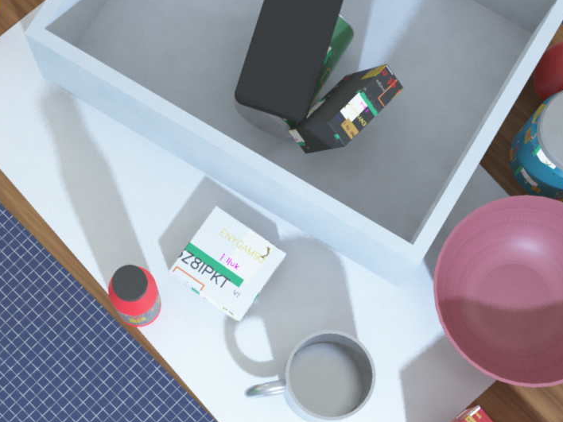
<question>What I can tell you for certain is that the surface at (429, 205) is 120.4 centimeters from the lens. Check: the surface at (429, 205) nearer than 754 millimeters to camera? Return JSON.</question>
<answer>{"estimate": false}</answer>
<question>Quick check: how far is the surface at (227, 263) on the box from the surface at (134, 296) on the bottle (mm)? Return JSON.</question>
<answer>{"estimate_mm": 138}</answer>
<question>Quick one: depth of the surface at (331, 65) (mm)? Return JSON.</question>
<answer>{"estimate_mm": 1181}</answer>
